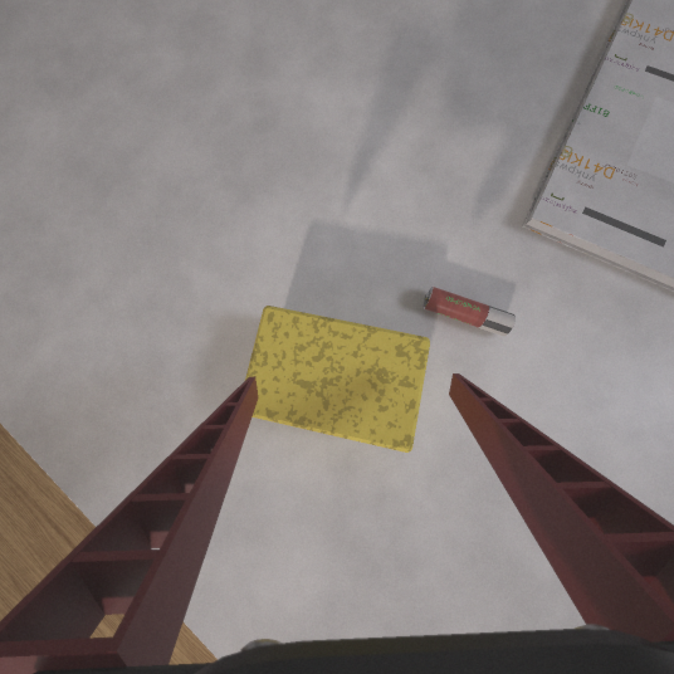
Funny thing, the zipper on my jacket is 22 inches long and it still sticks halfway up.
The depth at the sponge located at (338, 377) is 5.4 inches.
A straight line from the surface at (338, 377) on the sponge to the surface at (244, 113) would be 8.1 inches long.
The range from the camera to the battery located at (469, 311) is 6.4 inches.
